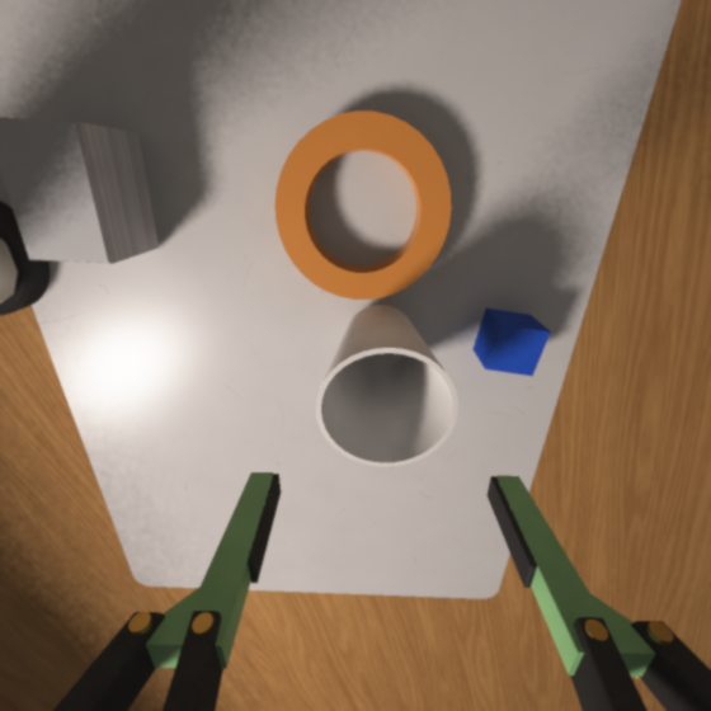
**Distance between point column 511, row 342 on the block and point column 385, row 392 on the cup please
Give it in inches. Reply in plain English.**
The distance is about 3.9 inches.

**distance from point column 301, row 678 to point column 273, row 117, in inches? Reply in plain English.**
Estimated: 27.7 inches.

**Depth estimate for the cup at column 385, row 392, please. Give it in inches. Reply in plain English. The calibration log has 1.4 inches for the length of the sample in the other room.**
Maybe 11 inches.

